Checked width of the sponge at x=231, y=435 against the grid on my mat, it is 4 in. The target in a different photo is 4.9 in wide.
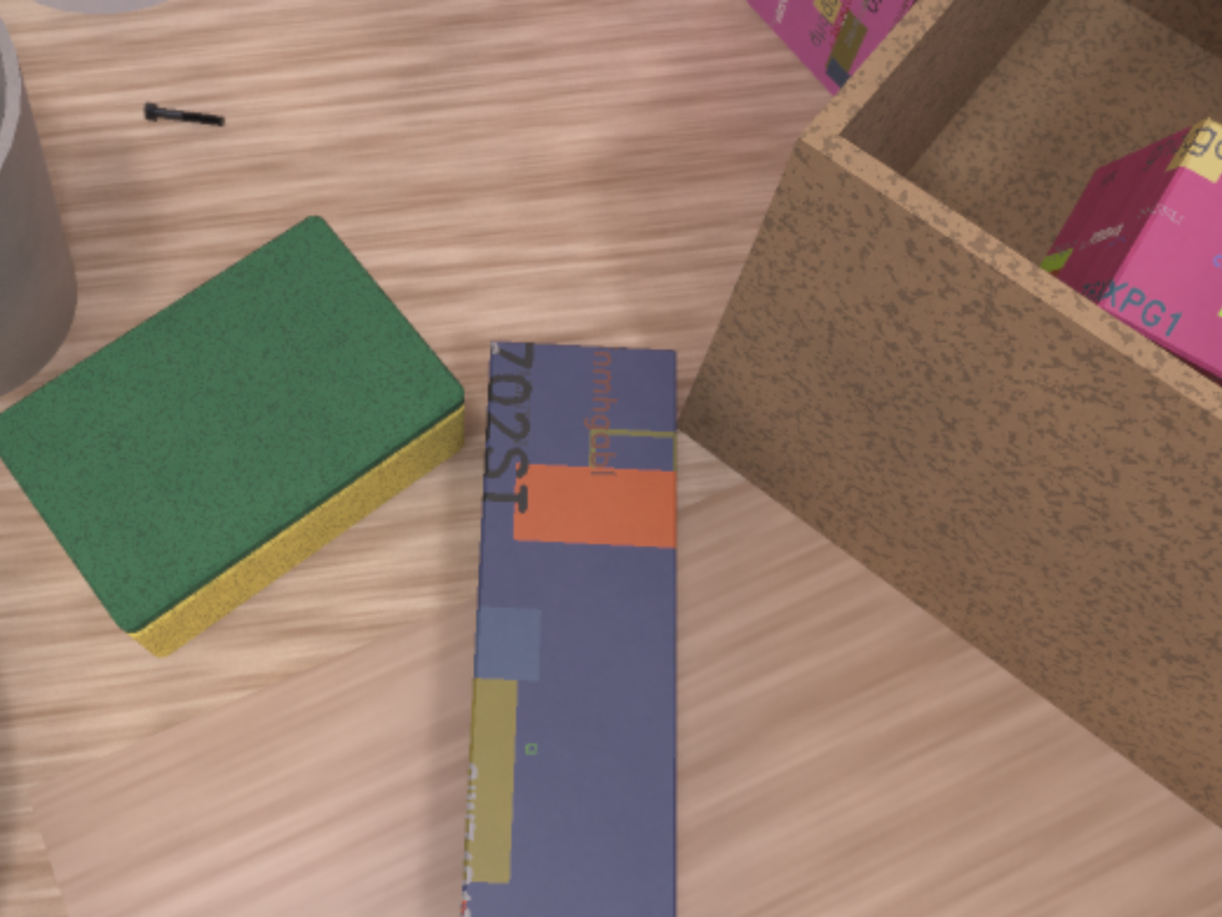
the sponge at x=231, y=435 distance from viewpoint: 11.4 in
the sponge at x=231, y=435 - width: 4 in
